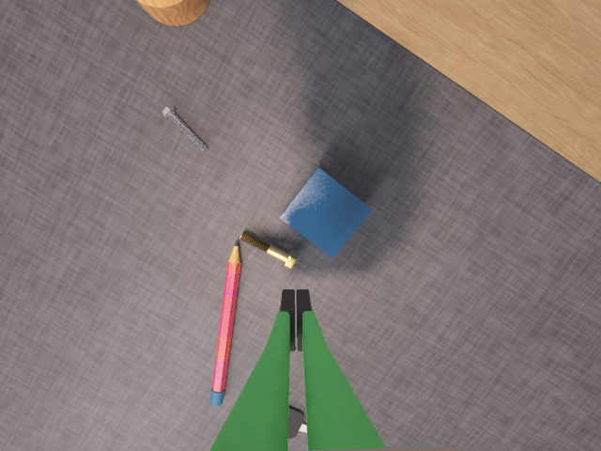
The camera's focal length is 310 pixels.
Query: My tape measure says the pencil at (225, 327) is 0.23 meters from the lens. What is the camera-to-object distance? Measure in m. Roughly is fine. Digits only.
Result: 0.23
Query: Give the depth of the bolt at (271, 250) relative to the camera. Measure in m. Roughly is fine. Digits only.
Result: 0.22
